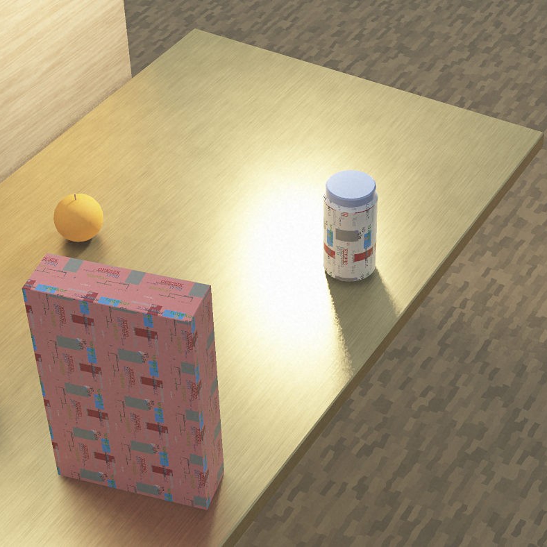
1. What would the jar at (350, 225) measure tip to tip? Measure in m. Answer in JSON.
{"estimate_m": 0.16}
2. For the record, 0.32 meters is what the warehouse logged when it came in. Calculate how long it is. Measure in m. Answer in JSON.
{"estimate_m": 0.32}
